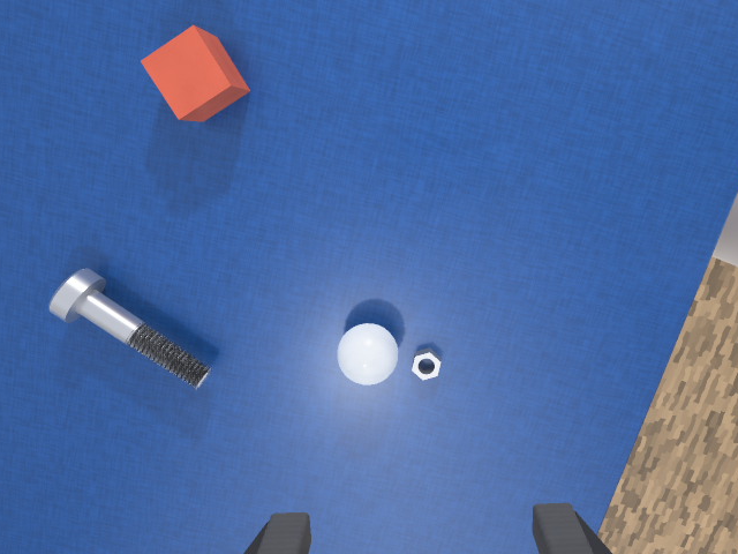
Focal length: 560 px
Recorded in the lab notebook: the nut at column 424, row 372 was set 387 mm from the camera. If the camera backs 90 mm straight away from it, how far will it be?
That would be 477 mm.

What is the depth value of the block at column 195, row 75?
The block at column 195, row 75 is at a depth of 325 mm.

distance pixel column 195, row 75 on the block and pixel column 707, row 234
A string stretched from pixel column 195, row 75 on the block to pixel column 707, row 234 would measure 331 mm.

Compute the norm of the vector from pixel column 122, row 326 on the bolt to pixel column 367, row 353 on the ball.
The Euclidean distance from pixel column 122, row 326 on the bolt to pixel column 367, row 353 on the ball measures 161 mm.

